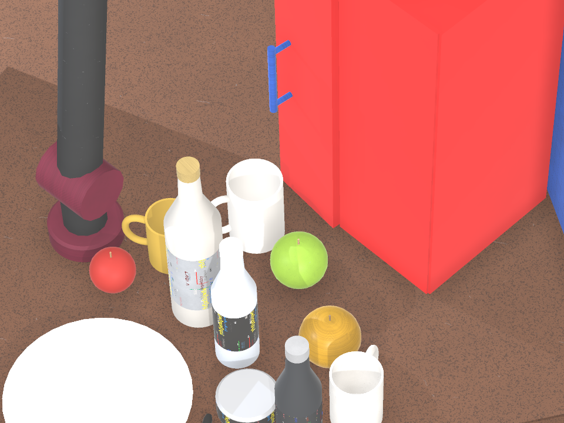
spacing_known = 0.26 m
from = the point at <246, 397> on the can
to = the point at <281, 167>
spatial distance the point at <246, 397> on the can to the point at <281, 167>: 0.26 m
